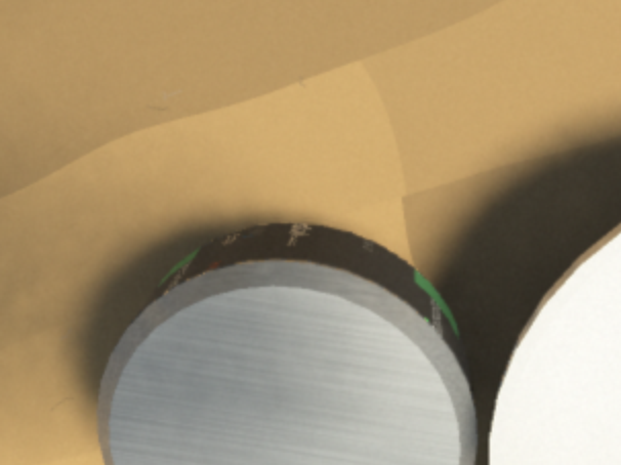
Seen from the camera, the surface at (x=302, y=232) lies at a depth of 20.2 cm.
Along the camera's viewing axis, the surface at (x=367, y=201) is 21 cm out.
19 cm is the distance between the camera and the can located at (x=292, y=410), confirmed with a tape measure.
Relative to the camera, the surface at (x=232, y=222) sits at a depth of 21.6 cm.
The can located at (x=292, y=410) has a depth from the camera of 19 cm.
